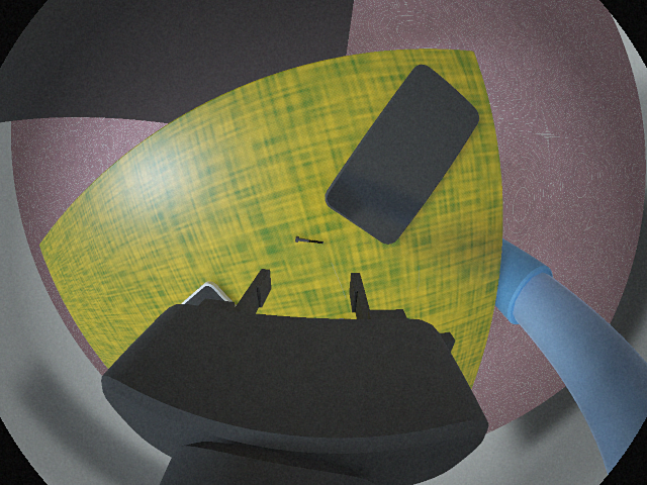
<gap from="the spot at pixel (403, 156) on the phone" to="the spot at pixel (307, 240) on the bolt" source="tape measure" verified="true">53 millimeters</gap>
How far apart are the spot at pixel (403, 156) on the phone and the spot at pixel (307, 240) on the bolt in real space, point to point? 53 millimeters
